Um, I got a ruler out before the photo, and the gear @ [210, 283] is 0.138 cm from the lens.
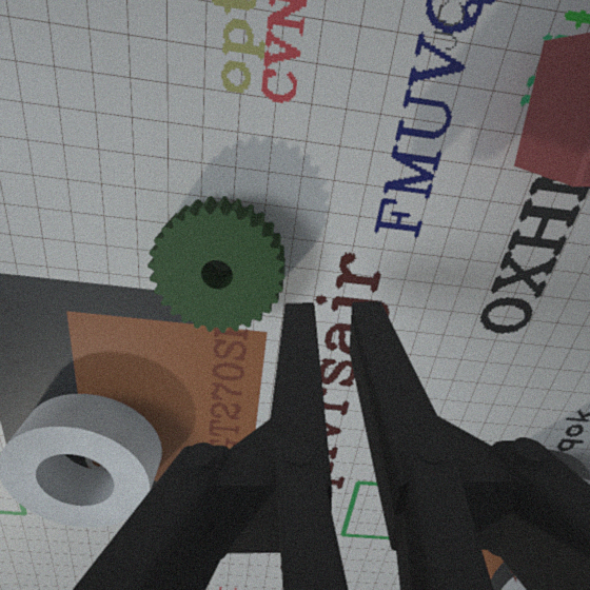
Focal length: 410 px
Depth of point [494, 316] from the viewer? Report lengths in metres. 0.161 m
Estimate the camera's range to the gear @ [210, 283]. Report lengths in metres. About 0.138 m, going by the photo. Is 0.138 cm a typo?
